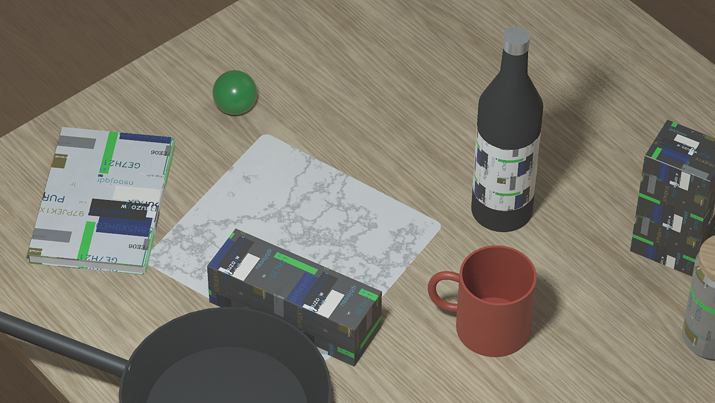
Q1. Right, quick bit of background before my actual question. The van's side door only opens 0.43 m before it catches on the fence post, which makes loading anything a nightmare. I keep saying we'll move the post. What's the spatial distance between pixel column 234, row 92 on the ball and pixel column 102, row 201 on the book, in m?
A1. 0.22 m

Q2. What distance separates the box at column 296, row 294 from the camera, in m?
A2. 2.65 m

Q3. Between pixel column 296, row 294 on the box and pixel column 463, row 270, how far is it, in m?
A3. 0.19 m

